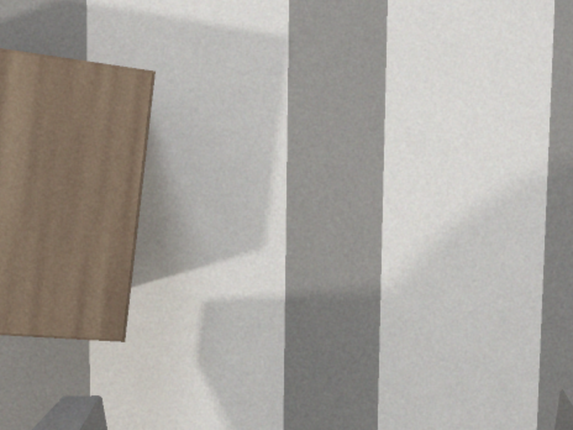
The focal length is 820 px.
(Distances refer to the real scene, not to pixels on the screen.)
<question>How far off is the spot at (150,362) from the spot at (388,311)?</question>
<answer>1.9 inches.</answer>
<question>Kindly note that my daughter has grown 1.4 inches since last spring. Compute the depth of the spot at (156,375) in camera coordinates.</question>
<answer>6.3 inches.</answer>
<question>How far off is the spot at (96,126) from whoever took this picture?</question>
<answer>4.5 inches.</answer>
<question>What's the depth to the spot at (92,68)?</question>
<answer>4.5 inches.</answer>
